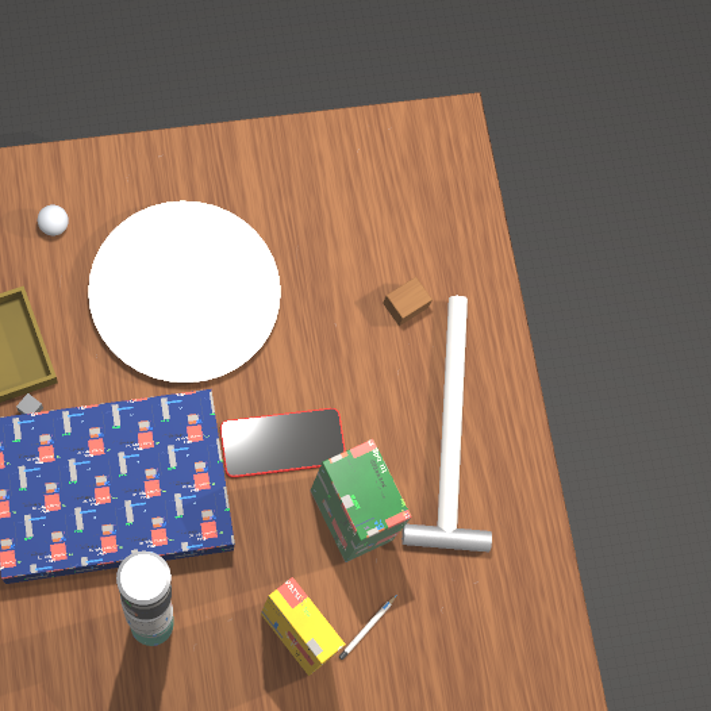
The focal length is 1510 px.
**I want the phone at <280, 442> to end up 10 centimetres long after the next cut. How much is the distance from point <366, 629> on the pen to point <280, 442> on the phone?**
26 centimetres

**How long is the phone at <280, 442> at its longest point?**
15 centimetres

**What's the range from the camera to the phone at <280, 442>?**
192 centimetres

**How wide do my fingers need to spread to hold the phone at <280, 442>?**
8 centimetres

